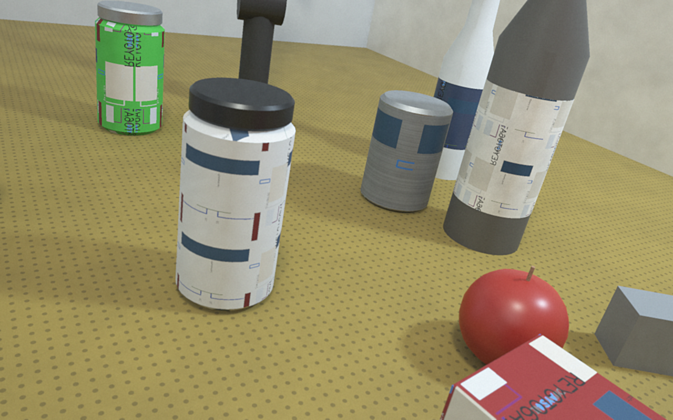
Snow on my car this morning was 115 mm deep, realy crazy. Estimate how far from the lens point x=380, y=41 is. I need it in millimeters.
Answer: 1429 mm
